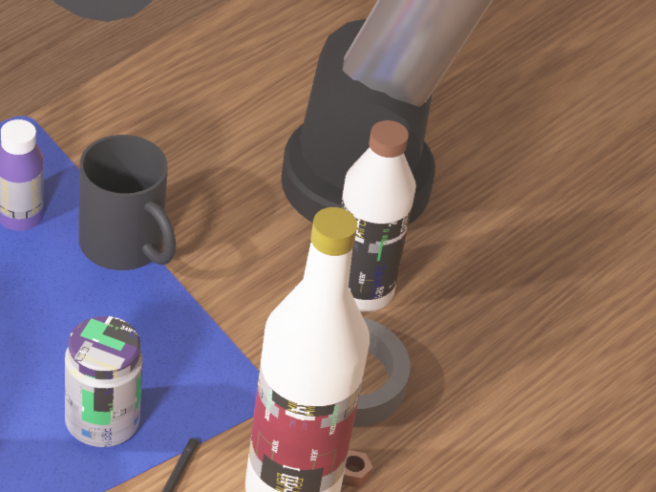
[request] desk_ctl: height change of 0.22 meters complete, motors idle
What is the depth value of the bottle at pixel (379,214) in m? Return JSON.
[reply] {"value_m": 1.52}
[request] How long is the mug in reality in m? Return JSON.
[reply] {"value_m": 0.12}
